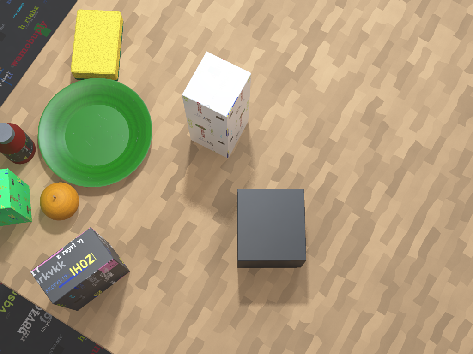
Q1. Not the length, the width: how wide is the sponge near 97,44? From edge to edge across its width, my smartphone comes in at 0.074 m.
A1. roughly 0.078 m

